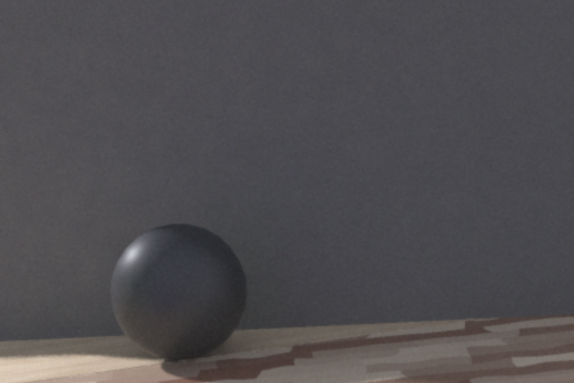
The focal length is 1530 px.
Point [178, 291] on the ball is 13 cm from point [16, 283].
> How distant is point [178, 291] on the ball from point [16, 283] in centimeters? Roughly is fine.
13 cm
